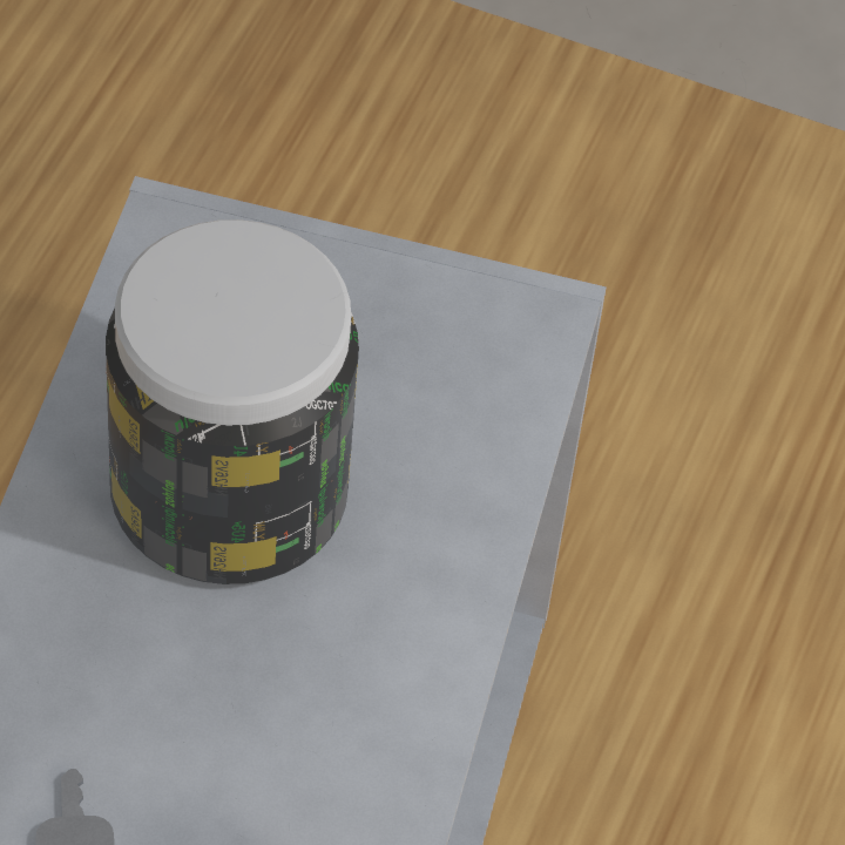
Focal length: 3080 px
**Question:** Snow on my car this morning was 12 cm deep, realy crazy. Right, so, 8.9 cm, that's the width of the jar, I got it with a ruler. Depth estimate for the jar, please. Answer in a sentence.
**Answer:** The camera is 107.1 cm from the jar.

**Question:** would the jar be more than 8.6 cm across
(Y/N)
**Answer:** Y

